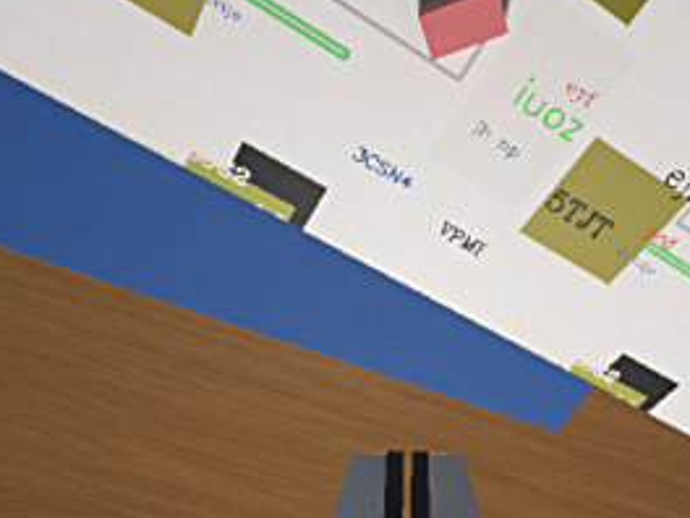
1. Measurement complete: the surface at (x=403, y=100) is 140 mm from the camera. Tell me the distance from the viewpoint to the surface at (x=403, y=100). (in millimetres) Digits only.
140
